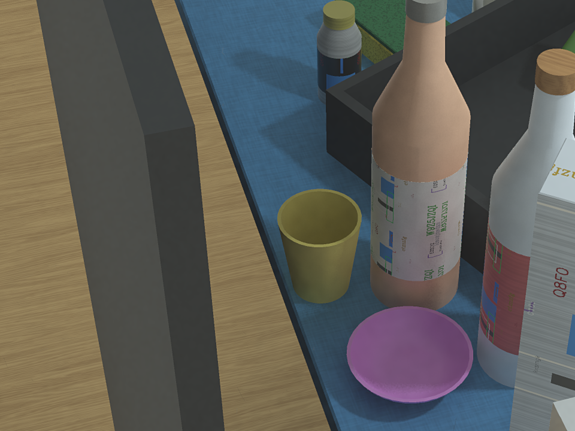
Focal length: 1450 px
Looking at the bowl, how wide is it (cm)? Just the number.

10.1

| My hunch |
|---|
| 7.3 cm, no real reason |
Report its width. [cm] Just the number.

10.1

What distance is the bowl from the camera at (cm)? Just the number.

118.1

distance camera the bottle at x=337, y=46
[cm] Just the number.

136.4

